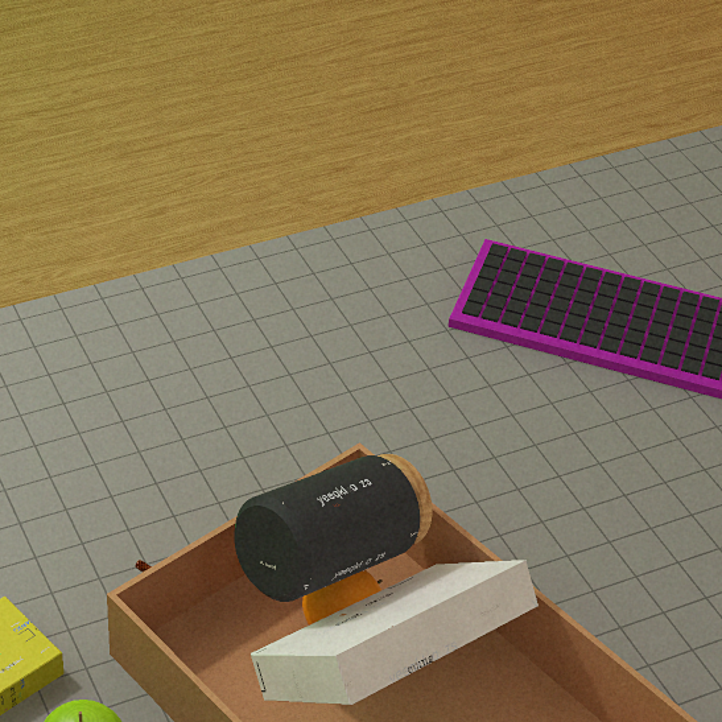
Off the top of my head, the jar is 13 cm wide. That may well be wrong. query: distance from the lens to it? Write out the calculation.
Actual size ≈ 7.8 cm
Edges: (312, 476), (354, 573)
Size in pixels = √((354 - 312)² + (573 - 476)²) = 106 px
Focal length ≈ 1660 px
Depth = focal length · actual size / size in pixels = 1660 · 7.8 / 106 = 122.2 cm
